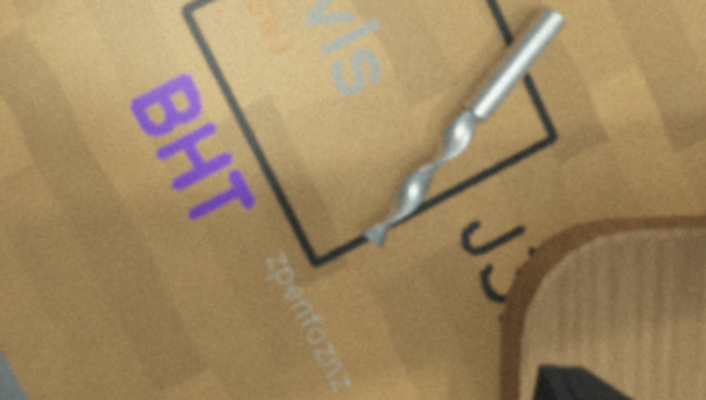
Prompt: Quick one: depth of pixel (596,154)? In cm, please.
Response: around 25 cm

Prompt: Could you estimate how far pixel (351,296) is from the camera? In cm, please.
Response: around 24.3 cm

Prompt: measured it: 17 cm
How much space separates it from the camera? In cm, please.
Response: 17 cm

